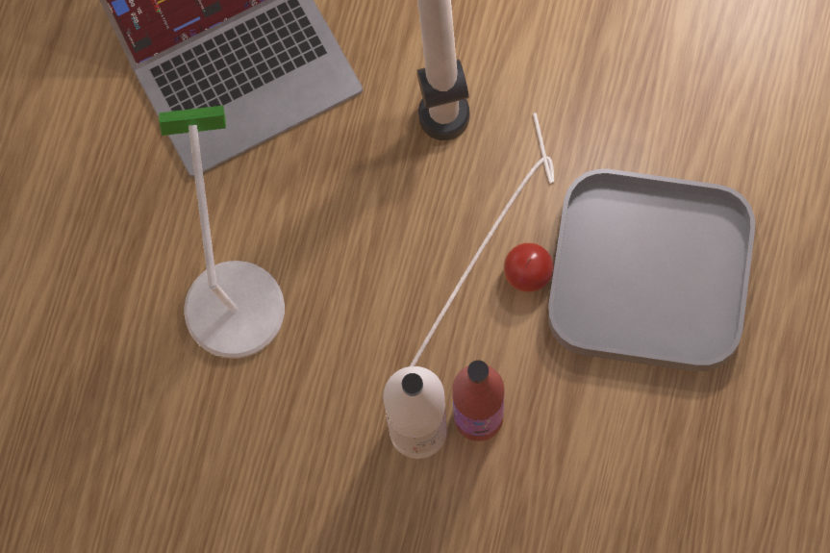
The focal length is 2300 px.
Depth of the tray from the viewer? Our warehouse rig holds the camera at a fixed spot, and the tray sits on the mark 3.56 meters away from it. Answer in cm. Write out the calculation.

Depth ~ 356.0 cm (given)
Answer: 356.0 cm
